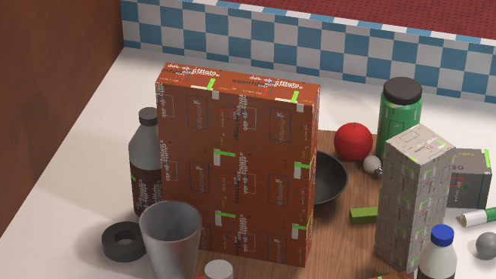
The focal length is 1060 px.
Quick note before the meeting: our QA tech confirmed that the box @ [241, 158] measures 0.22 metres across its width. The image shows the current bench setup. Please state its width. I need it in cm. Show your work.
Real size = 22.0 cm (your figure)
Answer: 22.0 cm
